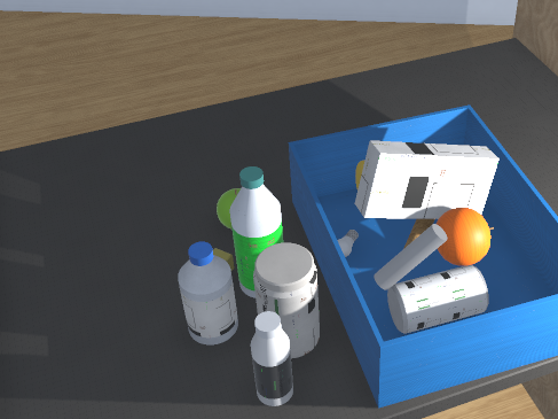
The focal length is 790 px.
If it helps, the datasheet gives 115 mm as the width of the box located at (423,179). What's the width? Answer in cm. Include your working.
True size ≈ 11.5 cm (given)
There's nothing to calculate: the width is 11.5 cm.
